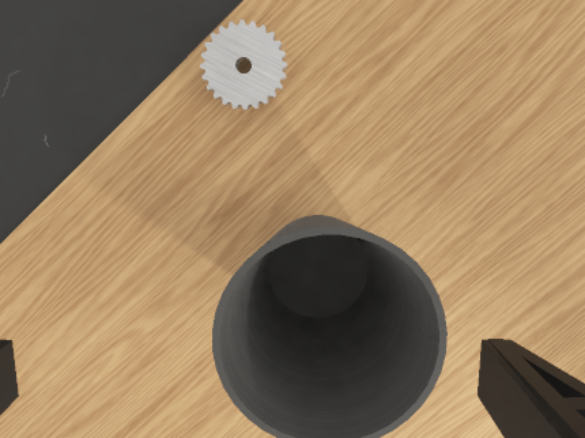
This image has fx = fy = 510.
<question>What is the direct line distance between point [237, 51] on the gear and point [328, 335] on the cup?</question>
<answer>about 16 cm</answer>
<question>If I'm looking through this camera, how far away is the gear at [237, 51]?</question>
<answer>about 26.6 cm</answer>
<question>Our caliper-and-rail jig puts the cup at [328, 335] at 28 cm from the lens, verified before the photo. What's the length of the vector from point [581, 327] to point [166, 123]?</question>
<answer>about 27.1 cm</answer>
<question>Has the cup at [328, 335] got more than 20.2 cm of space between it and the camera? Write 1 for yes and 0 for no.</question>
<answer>1</answer>
